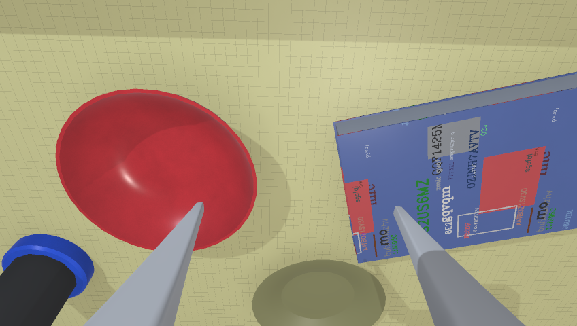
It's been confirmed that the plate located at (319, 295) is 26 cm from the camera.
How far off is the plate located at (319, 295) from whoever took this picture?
26 cm
